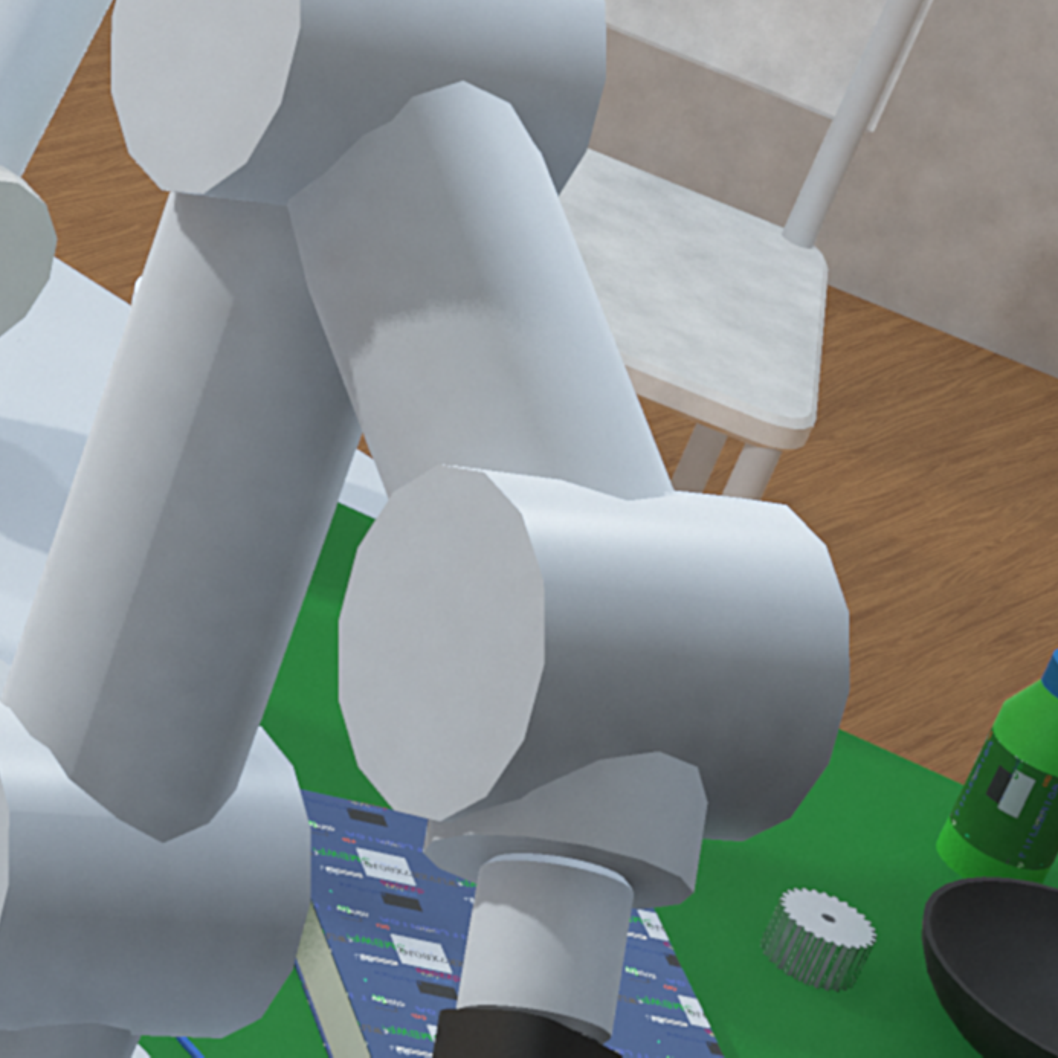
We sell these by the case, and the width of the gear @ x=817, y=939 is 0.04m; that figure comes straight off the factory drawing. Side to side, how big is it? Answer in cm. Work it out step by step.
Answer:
Real span = 4.0 cm, as given
No estimate is needed, so the answer is 4.0 cm.
